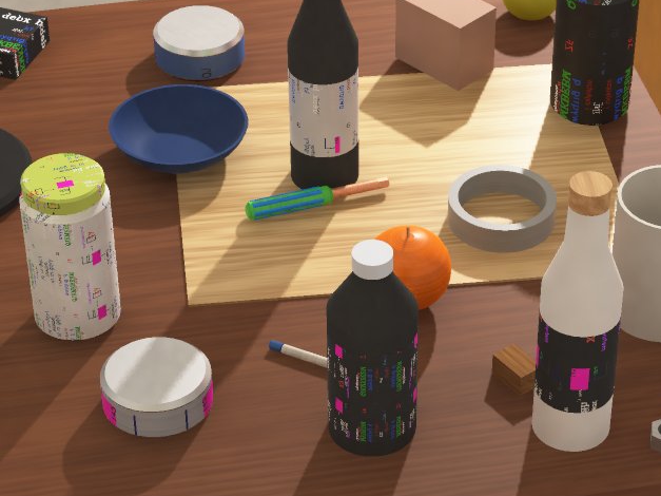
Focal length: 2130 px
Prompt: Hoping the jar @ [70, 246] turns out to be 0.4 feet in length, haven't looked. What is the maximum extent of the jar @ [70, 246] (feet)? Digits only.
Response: 0.5

